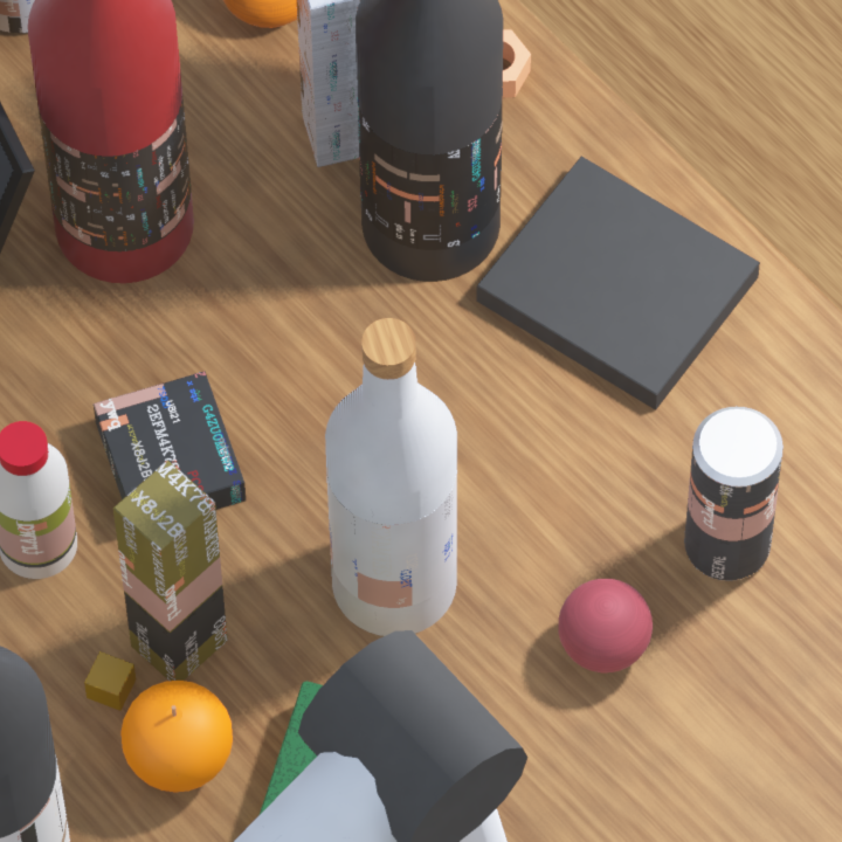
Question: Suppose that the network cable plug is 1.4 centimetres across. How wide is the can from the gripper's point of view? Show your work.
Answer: Distance ≈ 301.1 cm
Endpoints: (689, 490), (775, 497)
Size in pixels = √((775 - 689)² + (497 - 490)²) = 86 px
Focal length ≈ 5080 px
Physical size = distance · size in pixels / focal length = 301.1 · 86 / 5080 = 5.1 cm
